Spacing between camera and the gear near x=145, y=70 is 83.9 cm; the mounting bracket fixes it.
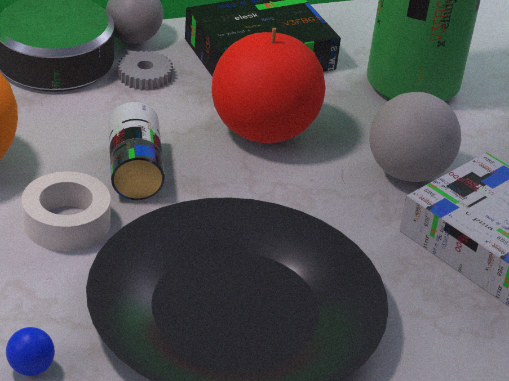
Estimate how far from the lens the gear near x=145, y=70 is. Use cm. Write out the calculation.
Depth ≈ 83.9 cm (as stated)
There's nothing to calculate: the depth is 83.9 cm.
